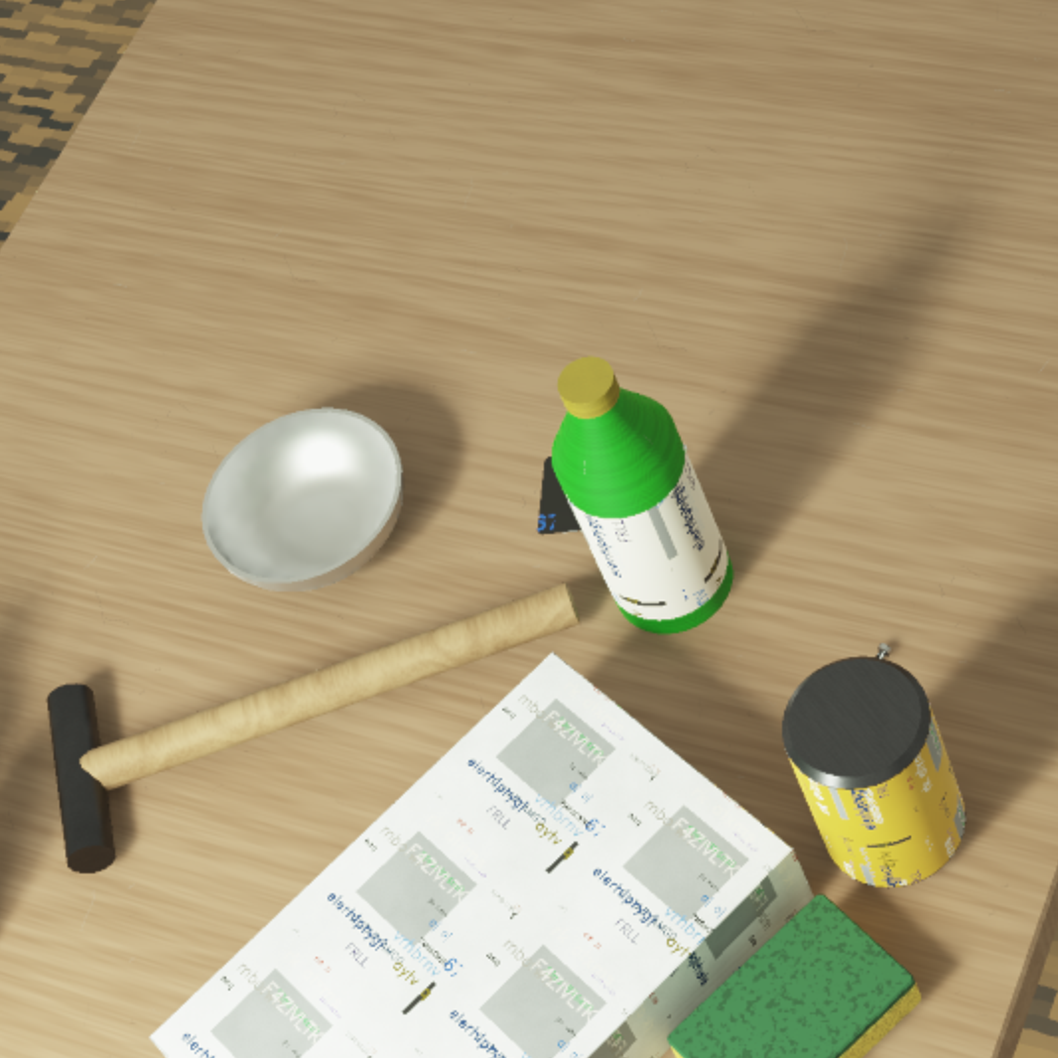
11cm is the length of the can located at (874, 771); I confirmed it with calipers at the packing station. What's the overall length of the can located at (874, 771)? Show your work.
Real size = 11.0 cm (as stated)
So the length is 11.0 cm.
